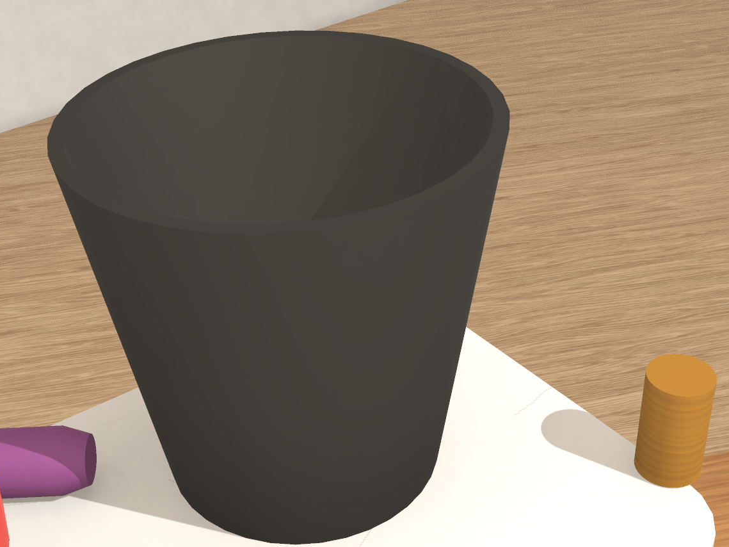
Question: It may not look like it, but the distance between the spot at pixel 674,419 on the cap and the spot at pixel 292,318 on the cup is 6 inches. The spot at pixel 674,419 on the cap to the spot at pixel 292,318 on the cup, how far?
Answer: 6 inches

